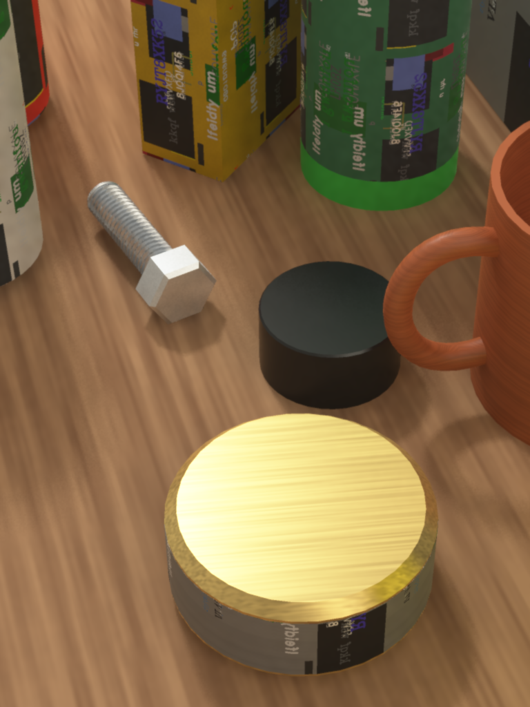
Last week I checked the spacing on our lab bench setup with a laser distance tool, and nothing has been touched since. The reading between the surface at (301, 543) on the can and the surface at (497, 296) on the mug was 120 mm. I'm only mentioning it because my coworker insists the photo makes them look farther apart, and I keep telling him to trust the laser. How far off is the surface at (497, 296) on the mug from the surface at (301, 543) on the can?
120 mm.
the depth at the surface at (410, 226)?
661 mm.
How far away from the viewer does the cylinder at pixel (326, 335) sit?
570 mm.
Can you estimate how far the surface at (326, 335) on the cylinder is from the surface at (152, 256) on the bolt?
83 mm.
